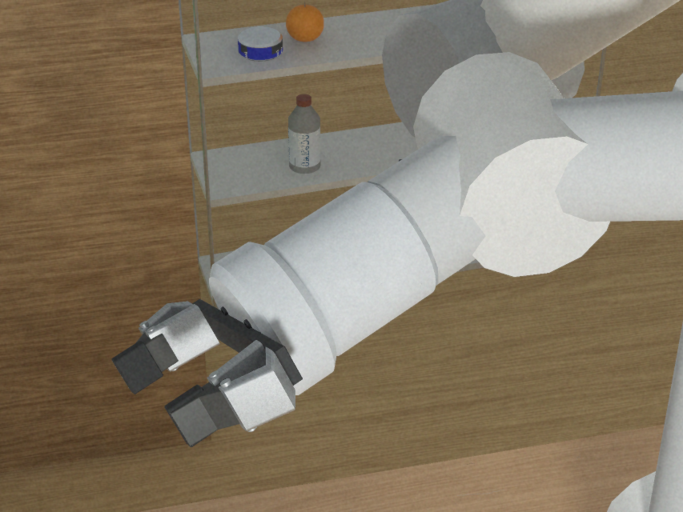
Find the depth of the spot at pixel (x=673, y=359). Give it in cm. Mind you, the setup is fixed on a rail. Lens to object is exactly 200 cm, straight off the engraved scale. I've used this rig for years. The depth is 200 cm.
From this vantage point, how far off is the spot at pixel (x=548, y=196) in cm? It's 46.7 cm away.
